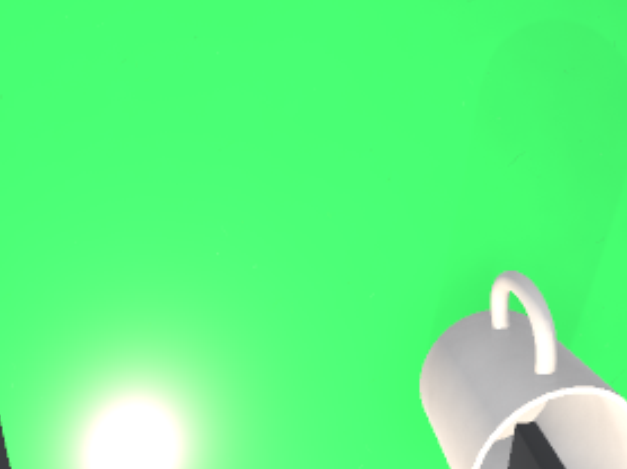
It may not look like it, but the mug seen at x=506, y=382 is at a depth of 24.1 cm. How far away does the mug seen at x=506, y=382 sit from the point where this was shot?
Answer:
24.1 cm
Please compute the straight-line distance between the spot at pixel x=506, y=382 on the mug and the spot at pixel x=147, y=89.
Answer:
20.9 cm
